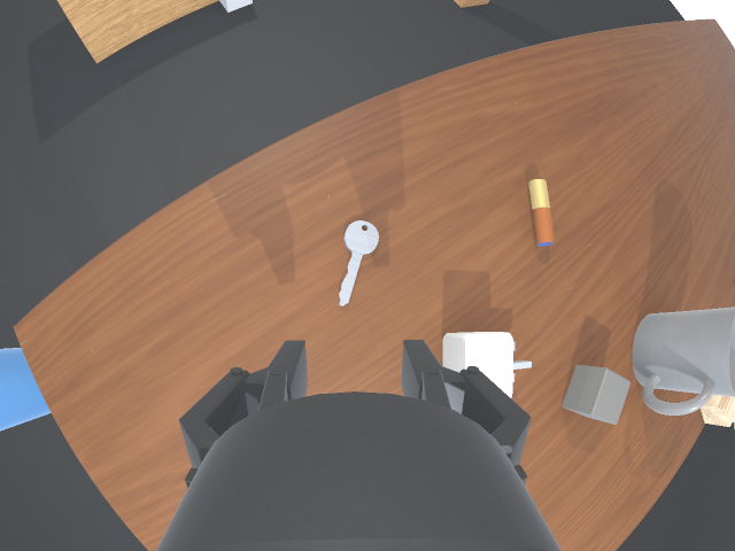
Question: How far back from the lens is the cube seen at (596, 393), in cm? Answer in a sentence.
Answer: The camera sees the cube seen at (596, 393) at a depth of 20.8 cm.

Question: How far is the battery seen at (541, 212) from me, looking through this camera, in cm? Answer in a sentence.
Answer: The scene depth at the battery seen at (541, 212) is 23.9 cm.

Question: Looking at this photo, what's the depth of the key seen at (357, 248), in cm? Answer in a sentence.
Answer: The distance from the camera to the key seen at (357, 248) is 21.8 cm.

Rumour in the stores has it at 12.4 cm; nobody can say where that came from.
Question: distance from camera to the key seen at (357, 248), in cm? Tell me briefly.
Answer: The key seen at (357, 248) sits 21.8 cm from the camera.

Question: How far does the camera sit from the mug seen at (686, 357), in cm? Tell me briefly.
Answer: The depth of the mug seen at (686, 357) is 19.9 cm.

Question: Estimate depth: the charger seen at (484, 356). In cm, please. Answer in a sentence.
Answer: The charger seen at (484, 356) has a depth from the camera of 19 cm.

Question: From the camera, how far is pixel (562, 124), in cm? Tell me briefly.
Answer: Along the camera's viewing axis, pixel (562, 124) is 27.4 cm out.

